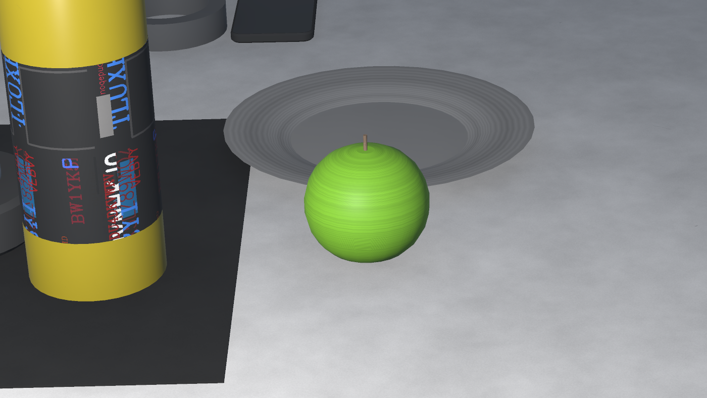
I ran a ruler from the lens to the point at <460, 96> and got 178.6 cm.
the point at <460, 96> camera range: 178.6 cm
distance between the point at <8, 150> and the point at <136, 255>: 33.7 cm
